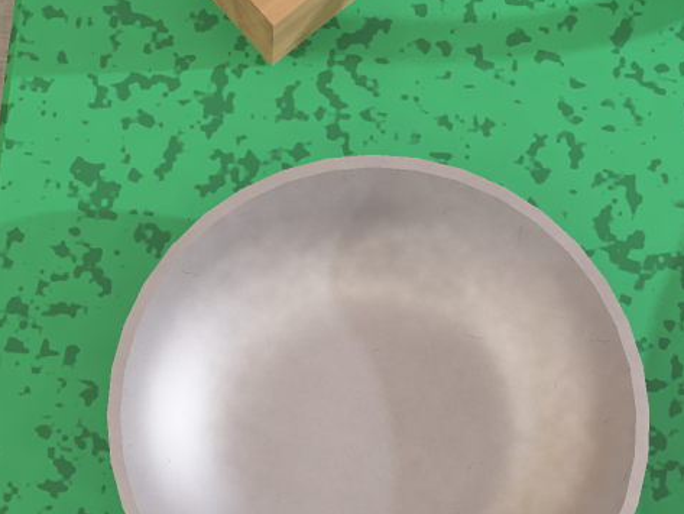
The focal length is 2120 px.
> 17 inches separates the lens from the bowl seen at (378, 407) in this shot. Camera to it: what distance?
17 inches.
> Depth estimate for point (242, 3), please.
17.3 inches.
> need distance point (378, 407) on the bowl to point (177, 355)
1.7 inches.
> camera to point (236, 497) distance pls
16.7 inches.
